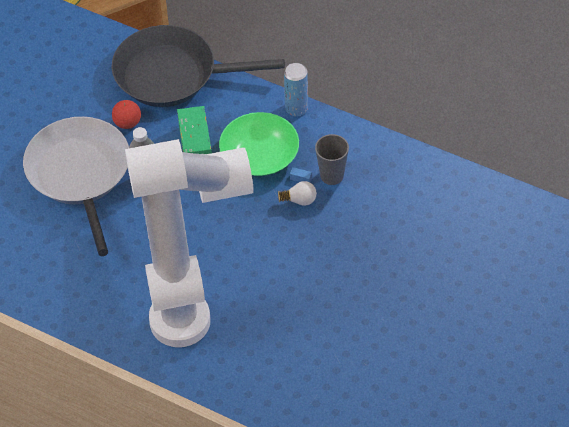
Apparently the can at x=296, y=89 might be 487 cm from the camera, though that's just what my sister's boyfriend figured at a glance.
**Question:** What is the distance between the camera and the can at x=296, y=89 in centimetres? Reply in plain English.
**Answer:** I'd estimate 390 cm.

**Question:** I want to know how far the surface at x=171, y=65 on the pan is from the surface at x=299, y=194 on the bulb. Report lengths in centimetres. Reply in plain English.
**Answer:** approx 52 cm

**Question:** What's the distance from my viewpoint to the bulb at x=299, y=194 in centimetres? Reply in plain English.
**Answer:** The bulb at x=299, y=194 sits about 379 cm away.

